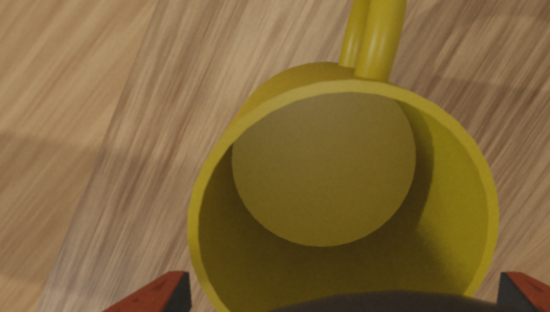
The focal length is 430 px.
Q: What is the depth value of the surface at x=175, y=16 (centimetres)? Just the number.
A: 17.9
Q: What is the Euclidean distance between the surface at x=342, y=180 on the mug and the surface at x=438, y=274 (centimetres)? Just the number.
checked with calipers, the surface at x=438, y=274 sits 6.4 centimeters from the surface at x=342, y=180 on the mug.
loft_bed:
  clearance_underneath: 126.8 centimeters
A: 6.4
